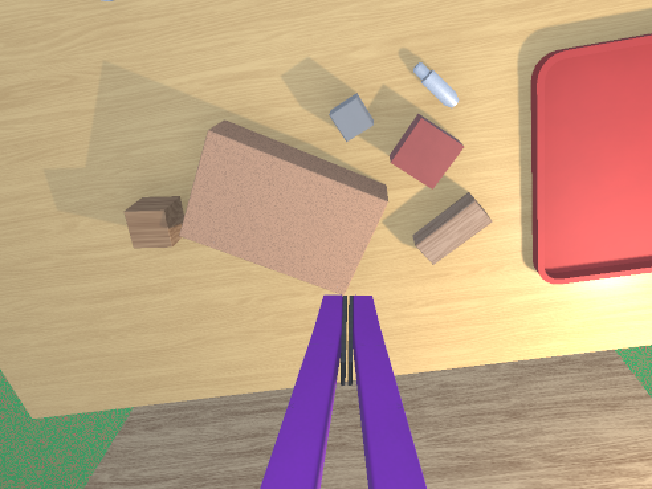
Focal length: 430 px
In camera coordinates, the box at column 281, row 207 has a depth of 418 mm.
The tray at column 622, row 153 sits 412 mm from the camera.
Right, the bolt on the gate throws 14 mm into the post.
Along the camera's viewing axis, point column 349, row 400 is 778 mm out.
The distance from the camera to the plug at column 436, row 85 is 388 mm.
